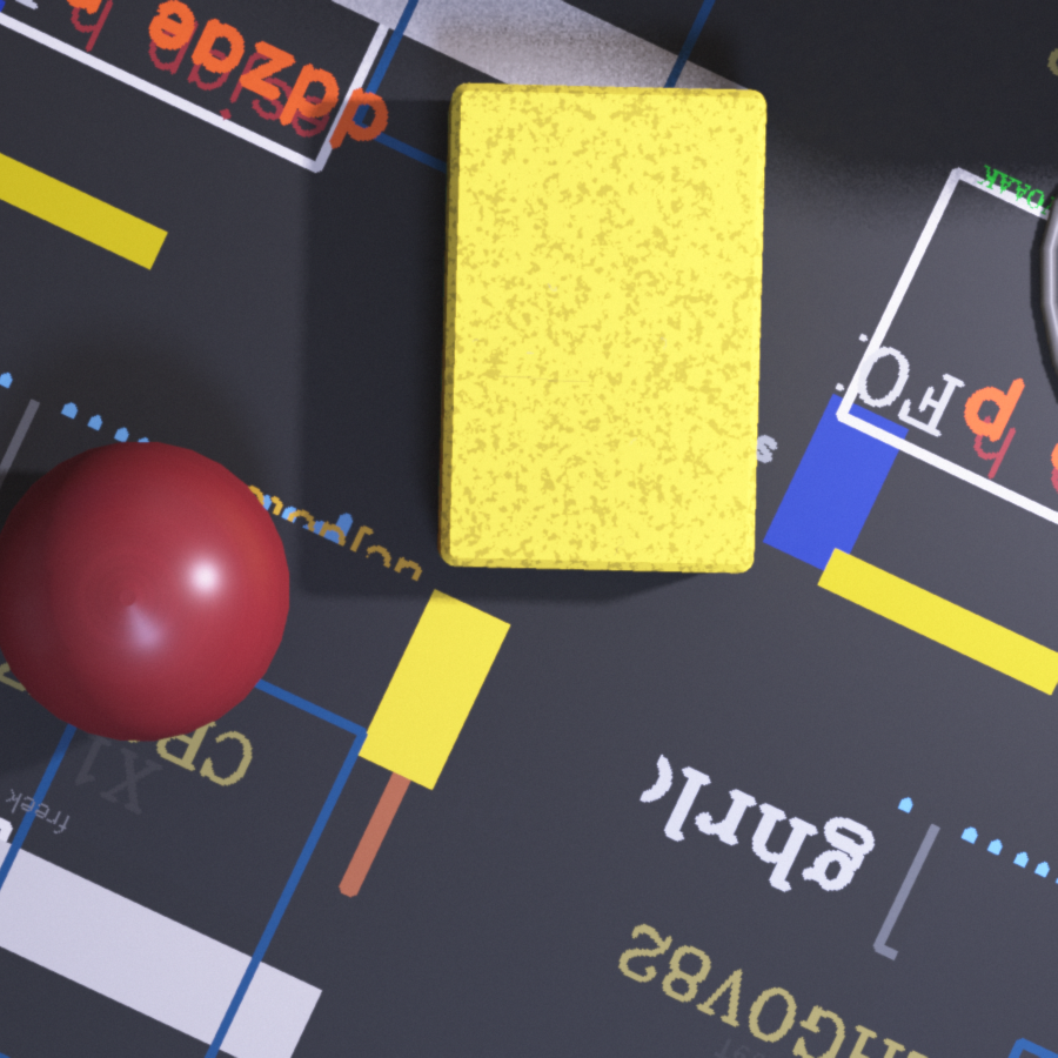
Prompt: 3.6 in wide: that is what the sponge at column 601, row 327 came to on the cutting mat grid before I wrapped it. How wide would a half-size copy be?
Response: 1.8 in

